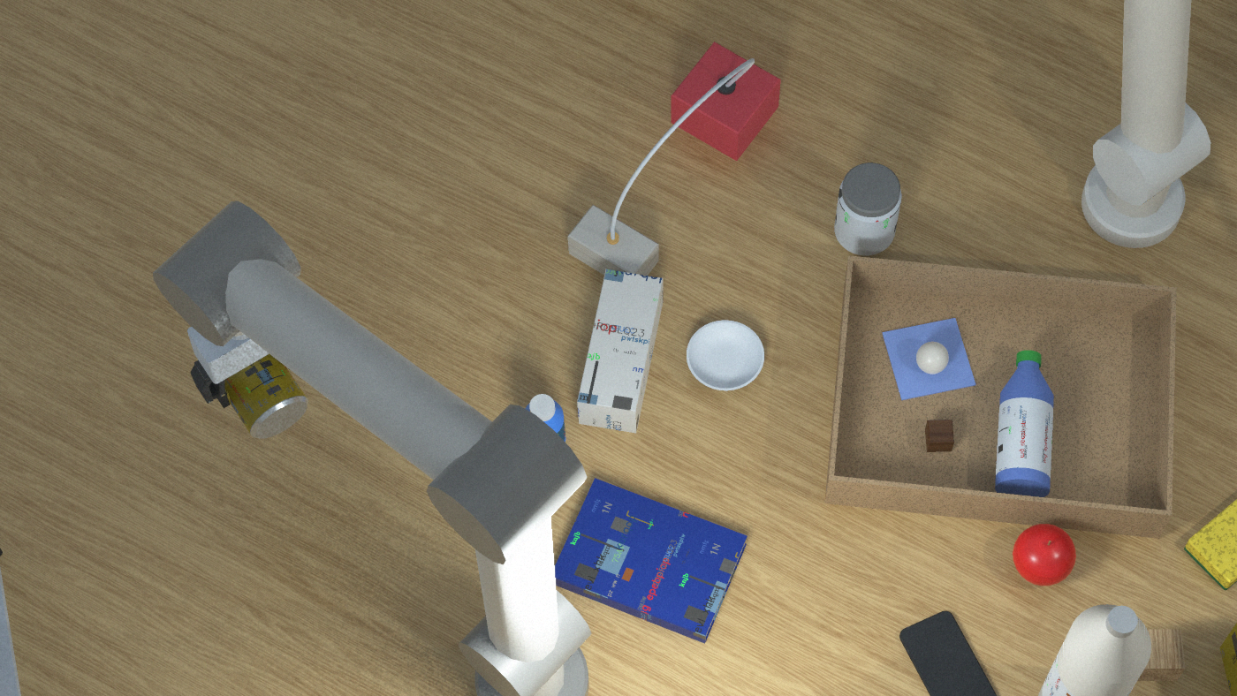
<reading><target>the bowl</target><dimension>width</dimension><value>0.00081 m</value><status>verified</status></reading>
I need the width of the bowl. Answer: That 0.00081 m doesn't fit this picture. I'd estimate 0.1 m.
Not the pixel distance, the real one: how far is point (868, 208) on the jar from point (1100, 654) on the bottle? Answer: 0.67 m
